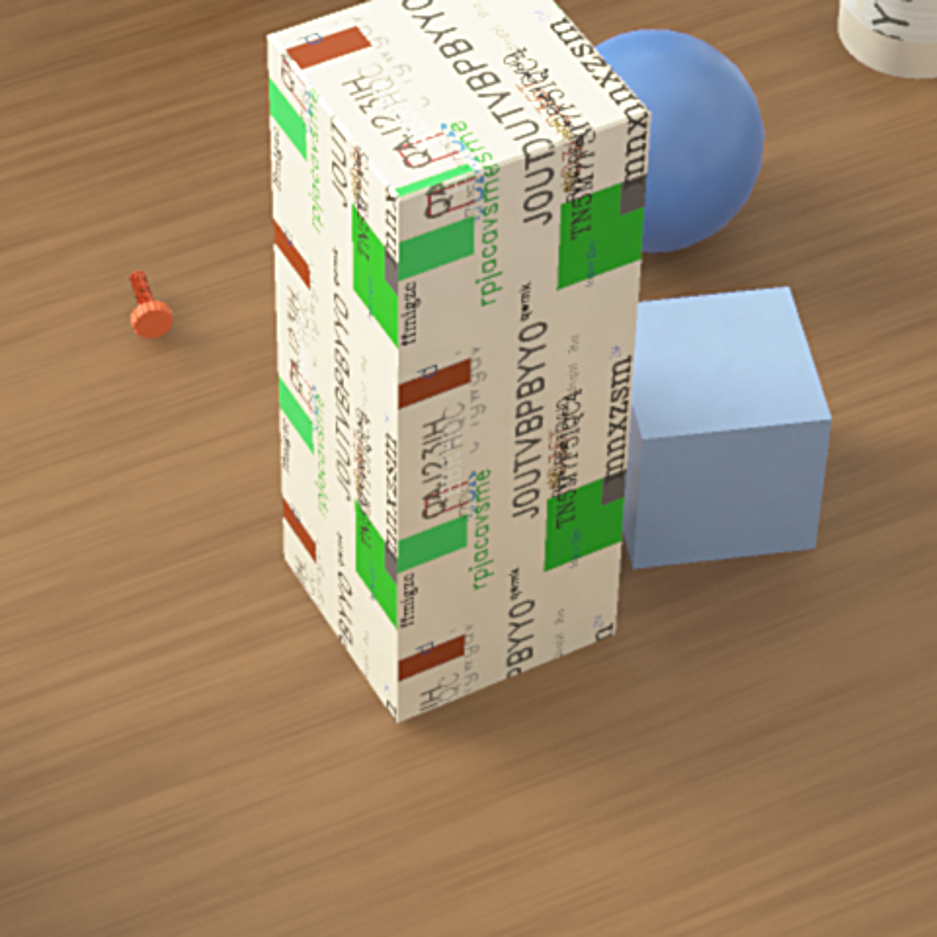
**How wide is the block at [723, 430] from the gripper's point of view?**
55 mm

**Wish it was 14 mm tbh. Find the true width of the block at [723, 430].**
55 mm

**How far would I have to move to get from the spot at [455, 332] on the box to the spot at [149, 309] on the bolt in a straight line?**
210 mm

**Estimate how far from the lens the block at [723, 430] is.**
972 mm

